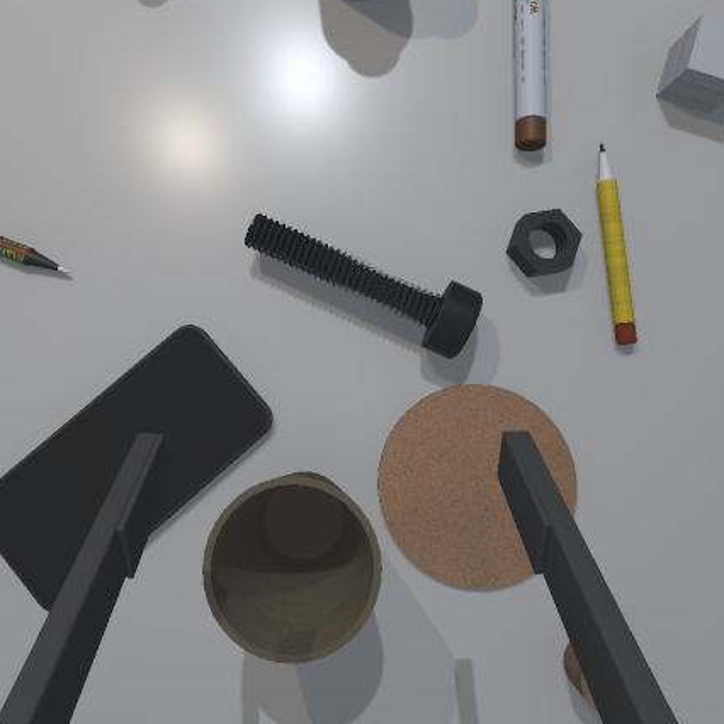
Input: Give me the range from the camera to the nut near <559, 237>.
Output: 13 inches
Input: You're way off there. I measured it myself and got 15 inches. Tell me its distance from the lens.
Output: 15 inches
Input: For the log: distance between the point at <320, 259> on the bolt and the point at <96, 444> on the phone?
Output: 6.9 inches
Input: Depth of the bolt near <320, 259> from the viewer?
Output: 13.9 inches
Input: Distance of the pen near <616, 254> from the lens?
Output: 15 inches
